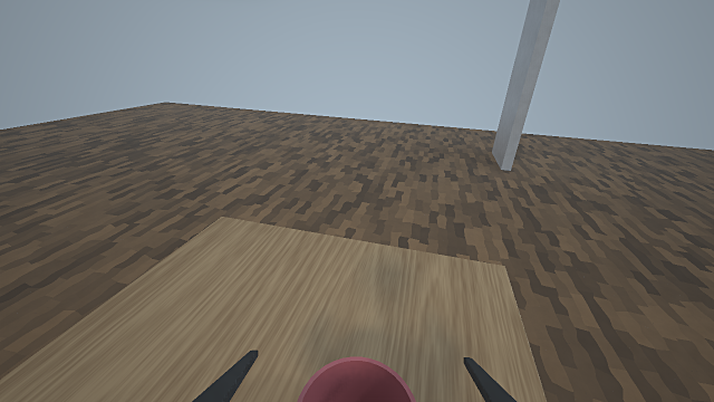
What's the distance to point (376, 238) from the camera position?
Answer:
I'd estimate 1586 mm.
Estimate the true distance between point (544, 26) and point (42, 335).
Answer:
That's roughly 3184 mm.
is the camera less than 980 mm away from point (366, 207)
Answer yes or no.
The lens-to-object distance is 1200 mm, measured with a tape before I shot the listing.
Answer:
No.
